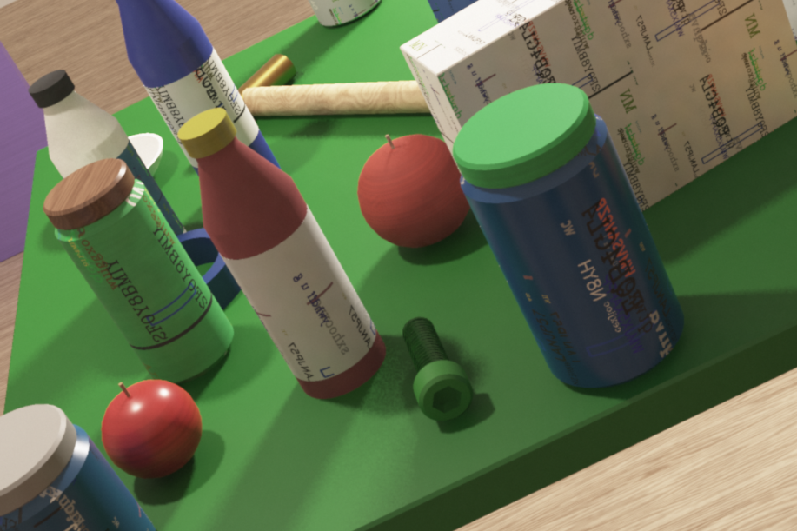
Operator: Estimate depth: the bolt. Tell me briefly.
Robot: The bolt sits about 794 mm away.
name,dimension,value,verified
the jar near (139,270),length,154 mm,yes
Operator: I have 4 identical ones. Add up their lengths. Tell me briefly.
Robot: Going by the figure you gave, it's 616 mm.
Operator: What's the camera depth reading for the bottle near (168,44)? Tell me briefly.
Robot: The depth is 1060 mm.
